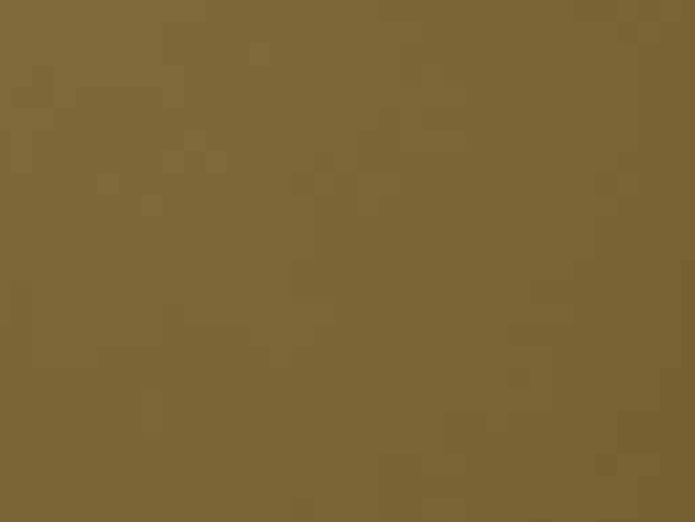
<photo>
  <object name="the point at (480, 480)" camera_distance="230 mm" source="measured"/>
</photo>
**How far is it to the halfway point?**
115 mm

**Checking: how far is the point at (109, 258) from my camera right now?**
about 204 mm

